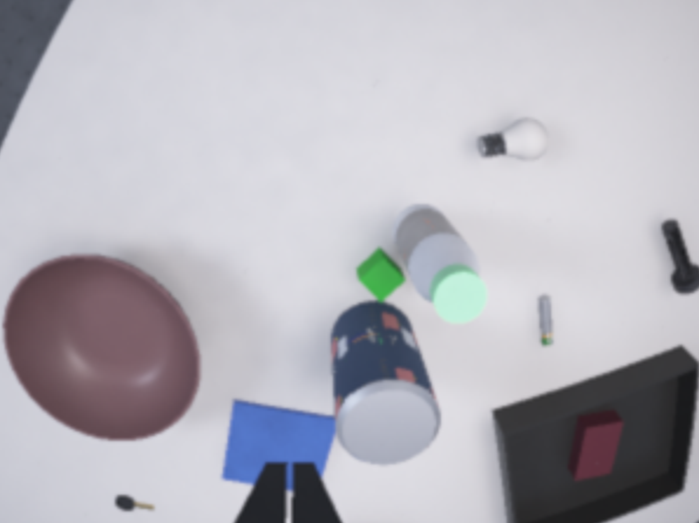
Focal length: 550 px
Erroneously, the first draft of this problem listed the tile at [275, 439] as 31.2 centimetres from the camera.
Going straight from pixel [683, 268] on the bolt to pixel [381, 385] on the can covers 29.2 centimetres.
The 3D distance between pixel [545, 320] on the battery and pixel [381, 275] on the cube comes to 14.8 centimetres.
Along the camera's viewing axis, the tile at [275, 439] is 46.4 centimetres out.
